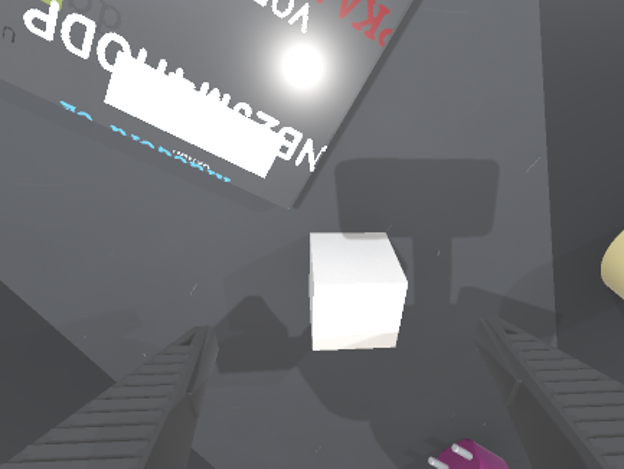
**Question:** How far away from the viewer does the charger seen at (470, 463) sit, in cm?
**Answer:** 22.6 cm

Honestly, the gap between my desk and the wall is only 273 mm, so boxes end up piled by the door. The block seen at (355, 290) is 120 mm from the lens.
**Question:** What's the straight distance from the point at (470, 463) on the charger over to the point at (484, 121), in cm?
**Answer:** 22.5 cm

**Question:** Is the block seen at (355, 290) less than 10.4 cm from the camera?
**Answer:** no

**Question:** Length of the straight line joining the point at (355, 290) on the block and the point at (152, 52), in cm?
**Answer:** 9.9 cm

